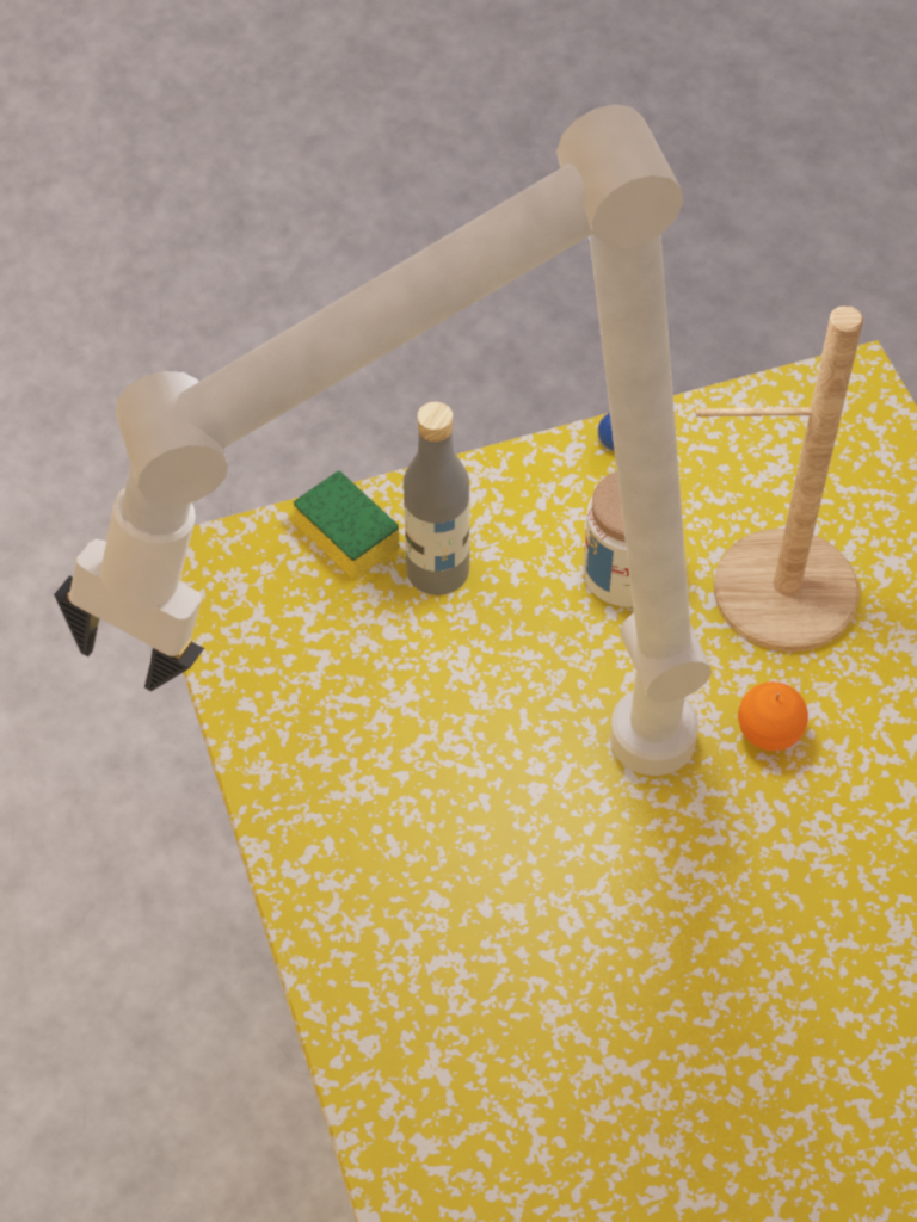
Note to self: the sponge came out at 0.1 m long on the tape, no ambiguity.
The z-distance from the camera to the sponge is 2 m.
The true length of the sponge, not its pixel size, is 0.1 m.
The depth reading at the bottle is 1.9 m.
